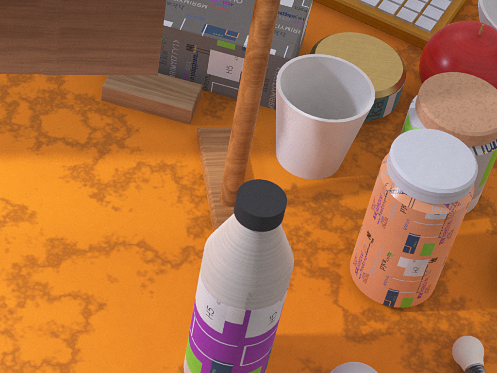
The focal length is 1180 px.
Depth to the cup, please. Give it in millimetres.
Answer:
965 millimeters
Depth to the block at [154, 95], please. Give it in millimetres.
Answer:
969 millimeters
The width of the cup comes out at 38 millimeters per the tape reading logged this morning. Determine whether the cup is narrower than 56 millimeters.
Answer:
yes
